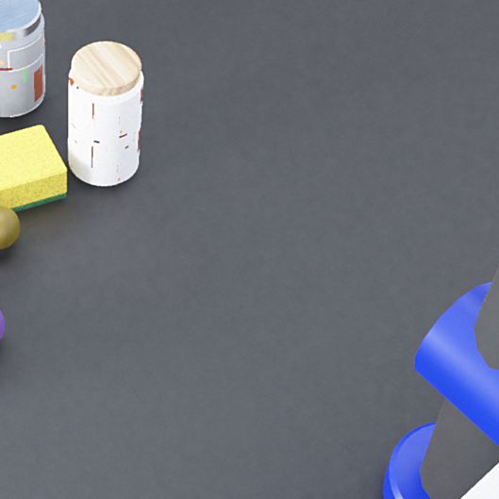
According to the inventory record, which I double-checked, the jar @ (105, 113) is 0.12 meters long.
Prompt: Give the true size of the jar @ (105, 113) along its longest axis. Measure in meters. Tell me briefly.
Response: Based on your figure, 0.12 meters.

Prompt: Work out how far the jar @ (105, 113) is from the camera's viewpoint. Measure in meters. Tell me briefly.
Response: 1.06 meters from the camera.

